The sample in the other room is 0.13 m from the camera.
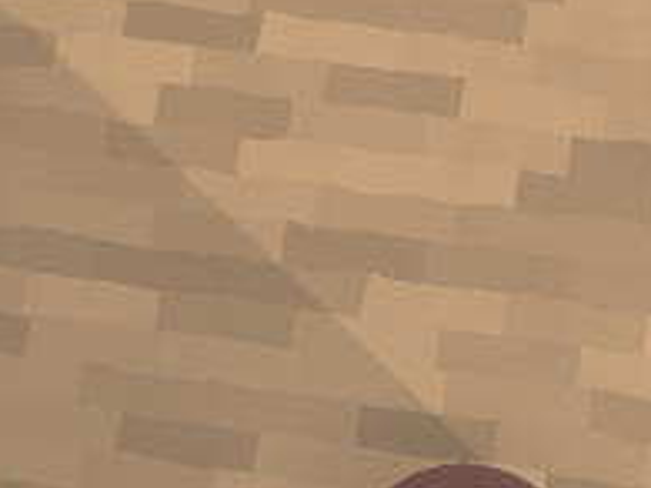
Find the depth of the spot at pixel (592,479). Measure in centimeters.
Around 33.3 cm
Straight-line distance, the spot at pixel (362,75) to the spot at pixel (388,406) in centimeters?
Around 9.3 cm
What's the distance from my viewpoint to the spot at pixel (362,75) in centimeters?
Around 36.1 cm
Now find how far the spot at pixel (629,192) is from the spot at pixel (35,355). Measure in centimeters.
Around 17.1 cm
